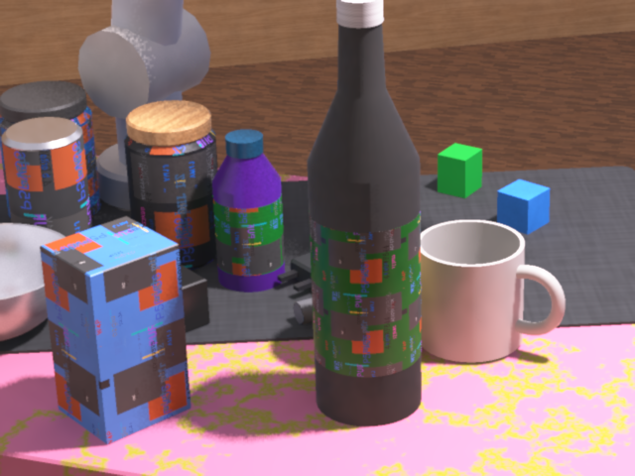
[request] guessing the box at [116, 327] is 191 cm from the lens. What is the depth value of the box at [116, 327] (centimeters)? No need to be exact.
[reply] around 113 cm
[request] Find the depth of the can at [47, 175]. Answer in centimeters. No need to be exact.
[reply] around 134 cm
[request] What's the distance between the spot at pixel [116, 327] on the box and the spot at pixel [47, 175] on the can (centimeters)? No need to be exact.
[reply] around 25 cm
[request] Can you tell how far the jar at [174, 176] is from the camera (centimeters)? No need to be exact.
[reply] around 135 cm
